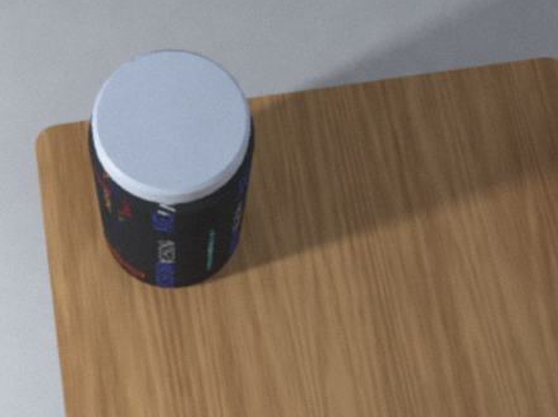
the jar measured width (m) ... 0.071
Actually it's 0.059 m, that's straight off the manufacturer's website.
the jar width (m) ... 0.059
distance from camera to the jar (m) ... 0.439
